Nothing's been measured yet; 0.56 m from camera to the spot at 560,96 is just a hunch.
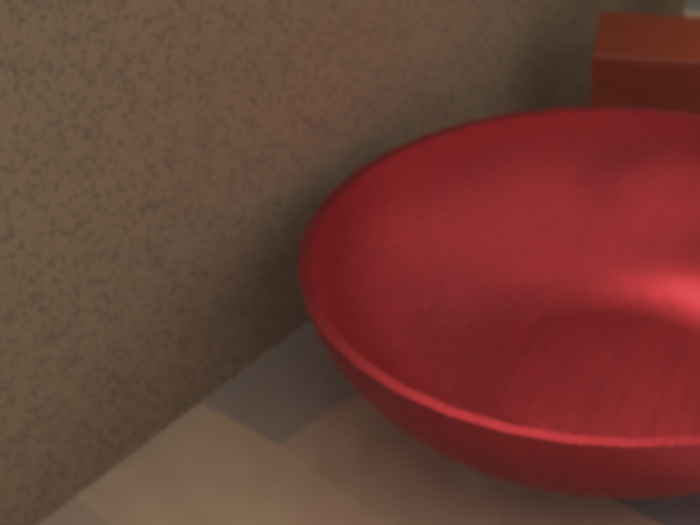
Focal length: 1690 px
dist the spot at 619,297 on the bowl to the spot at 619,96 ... 0.075 m
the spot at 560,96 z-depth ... 0.563 m
